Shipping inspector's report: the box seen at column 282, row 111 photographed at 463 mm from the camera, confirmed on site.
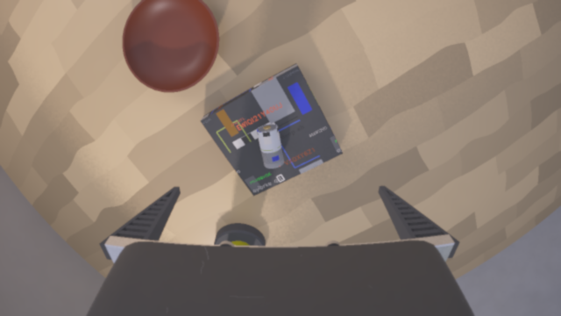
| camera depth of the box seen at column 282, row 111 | 463 mm. |
